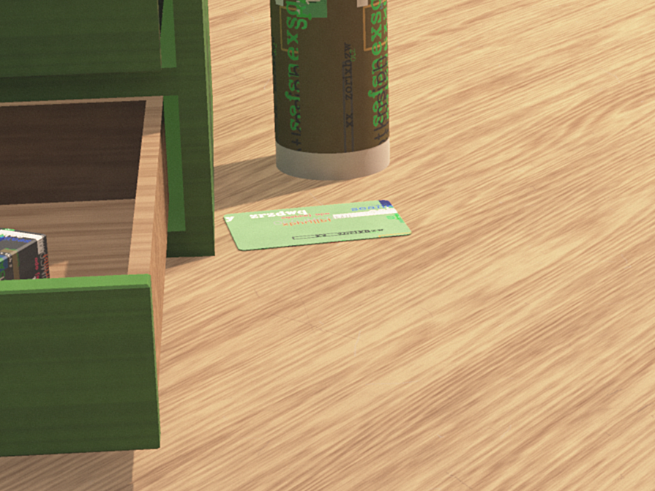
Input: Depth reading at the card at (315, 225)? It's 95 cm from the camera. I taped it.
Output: 95 cm
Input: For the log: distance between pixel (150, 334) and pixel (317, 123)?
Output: 35.5 cm
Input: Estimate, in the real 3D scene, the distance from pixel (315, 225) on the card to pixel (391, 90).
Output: 25.3 cm
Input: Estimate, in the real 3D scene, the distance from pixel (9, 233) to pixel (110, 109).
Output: 12.9 cm
